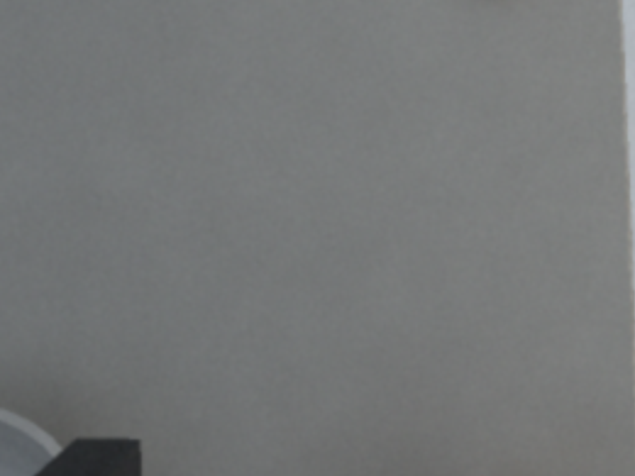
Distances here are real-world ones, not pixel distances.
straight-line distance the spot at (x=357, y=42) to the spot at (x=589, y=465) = 18 centimetres
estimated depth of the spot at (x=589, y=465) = 28.9 centimetres
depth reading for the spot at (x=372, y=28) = 35.2 centimetres
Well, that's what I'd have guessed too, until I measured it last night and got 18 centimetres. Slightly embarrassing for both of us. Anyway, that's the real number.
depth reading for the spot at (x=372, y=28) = 18 centimetres
